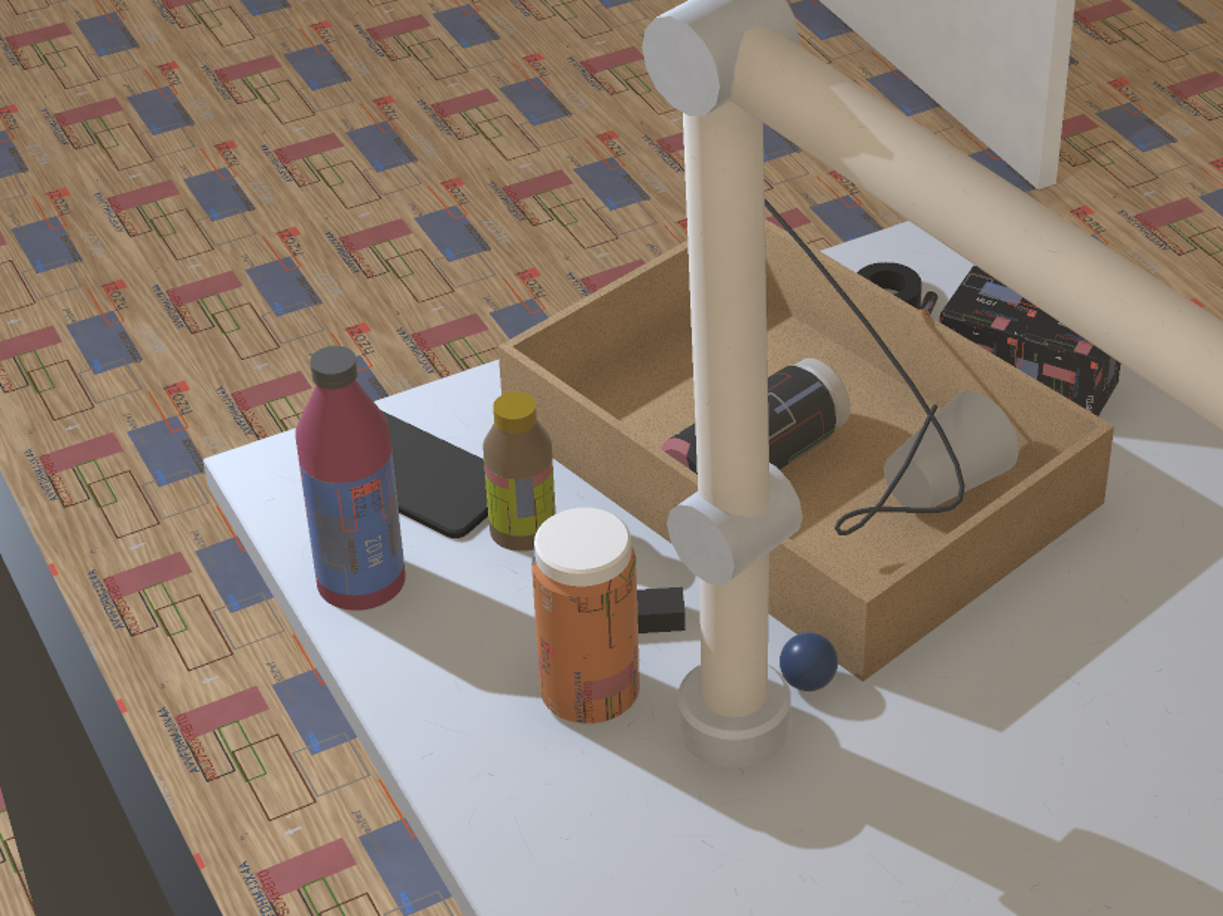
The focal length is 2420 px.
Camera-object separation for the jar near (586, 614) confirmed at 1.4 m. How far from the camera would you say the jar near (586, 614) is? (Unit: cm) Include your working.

Depth = 140.0 cm (given)
No estimate is needed, so the answer is 140.0 cm.
